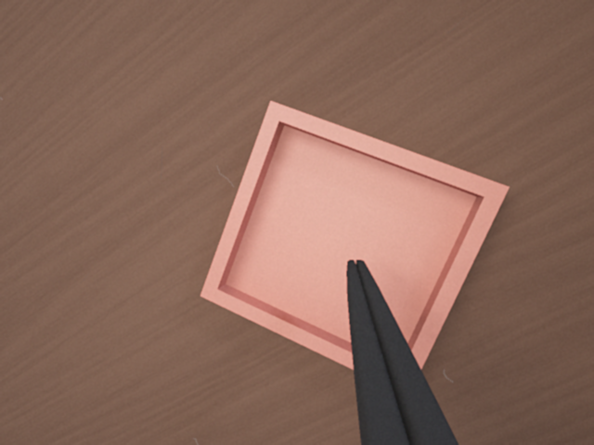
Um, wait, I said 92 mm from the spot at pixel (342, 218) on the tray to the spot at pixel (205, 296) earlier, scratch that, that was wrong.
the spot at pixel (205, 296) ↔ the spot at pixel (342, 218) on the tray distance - 74 mm
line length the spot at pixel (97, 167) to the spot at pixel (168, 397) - 129 mm
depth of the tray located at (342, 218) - 154 mm
